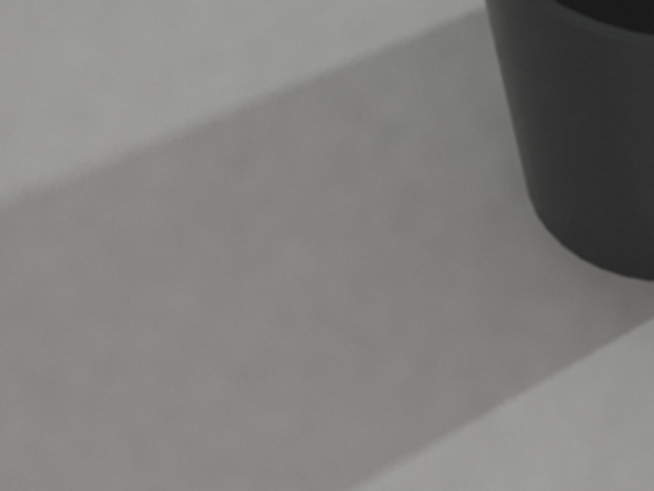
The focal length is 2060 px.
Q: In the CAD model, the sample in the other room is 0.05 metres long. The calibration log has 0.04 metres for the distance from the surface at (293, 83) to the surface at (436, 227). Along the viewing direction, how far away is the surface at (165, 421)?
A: 0.31 metres.
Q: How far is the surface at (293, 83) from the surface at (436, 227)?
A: 0.04 metres.
